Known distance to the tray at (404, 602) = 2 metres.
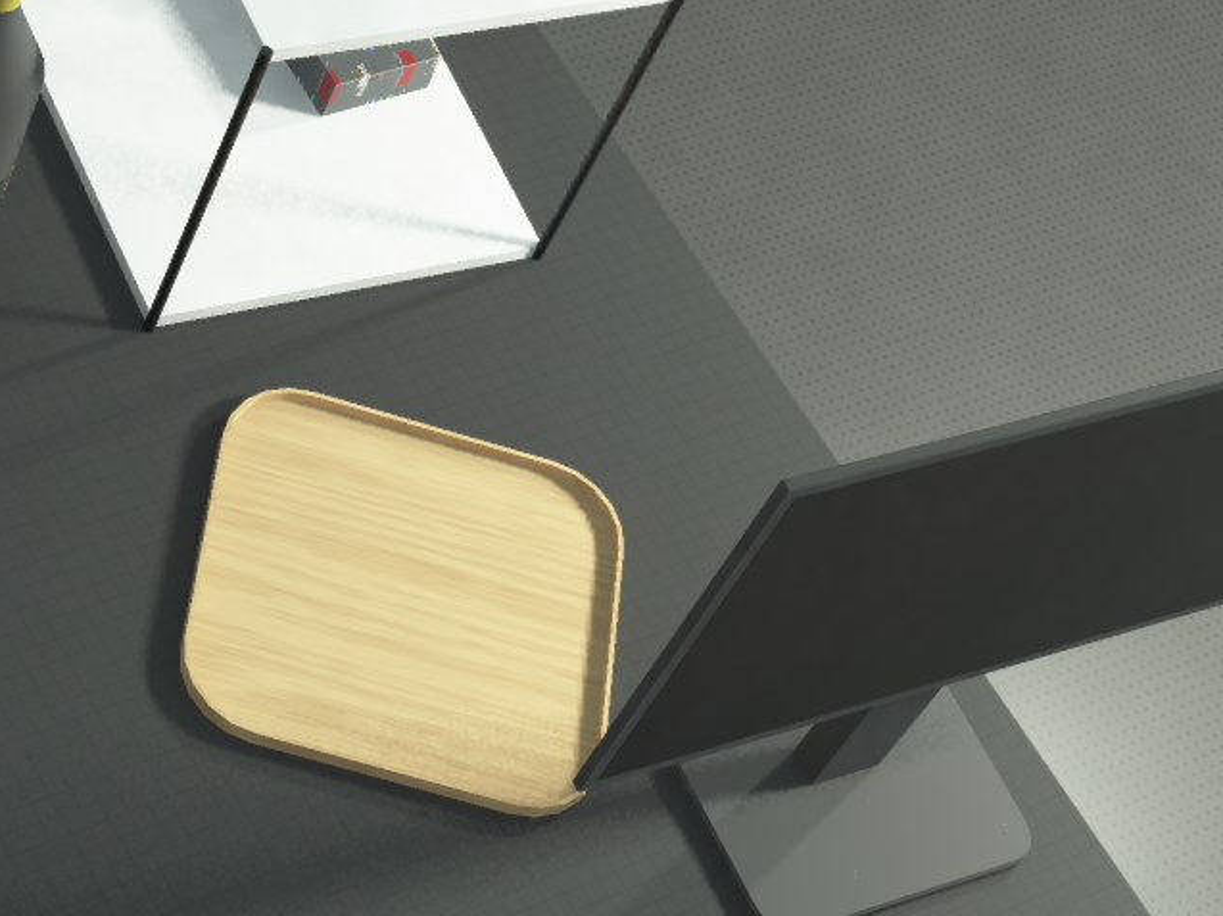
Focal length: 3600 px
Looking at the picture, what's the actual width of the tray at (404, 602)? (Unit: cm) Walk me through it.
Depth ≈ 200.0 cm (given)
Edges: (201, 545), (611, 658)
Span in the image = √((611 - 201)² + (658 - 545)²) = 425 px
Real span = depth × span in the image / focal length = 200.0 × 425 / 3600 = 23.6 cm
